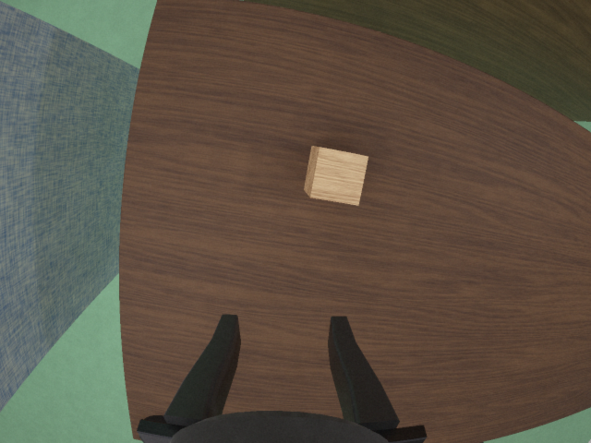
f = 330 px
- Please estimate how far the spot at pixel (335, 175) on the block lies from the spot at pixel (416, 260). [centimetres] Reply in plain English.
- The 3D distance between the spot at pixel (335, 175) on the block and the spot at pixel (416, 260) comes to 17.5 centimetres.
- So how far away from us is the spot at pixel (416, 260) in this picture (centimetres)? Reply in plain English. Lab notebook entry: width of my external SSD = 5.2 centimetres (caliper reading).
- Seen from the camera, the spot at pixel (416, 260) lies at a depth of 40.6 centimetres.
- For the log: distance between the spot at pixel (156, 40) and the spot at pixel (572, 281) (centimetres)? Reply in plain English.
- Taking depth into account, the spot at pixel (156, 40) and the spot at pixel (572, 281) are 75.8 centimetres apart.
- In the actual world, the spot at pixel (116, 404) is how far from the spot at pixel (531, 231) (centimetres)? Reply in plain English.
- Between the spot at pixel (116, 404) and the spot at pixel (531, 231), the distance is 190.9 centimetres.
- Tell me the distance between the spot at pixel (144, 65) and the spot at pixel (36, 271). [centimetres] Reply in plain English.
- The vector from the spot at pixel (144, 65) to the spot at pixel (36, 271) has a length of 51.1 centimetres.
